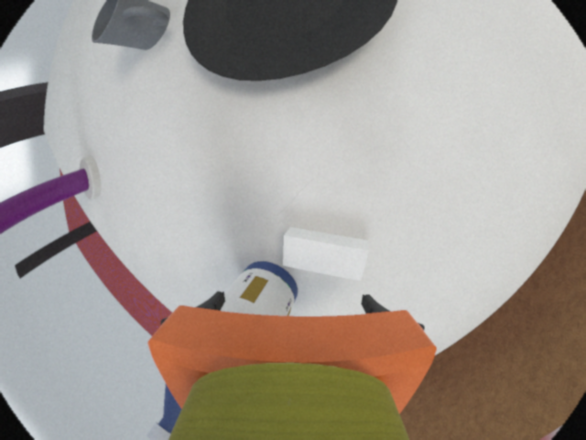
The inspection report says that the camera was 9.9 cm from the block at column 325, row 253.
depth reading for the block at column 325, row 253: 9.9 cm
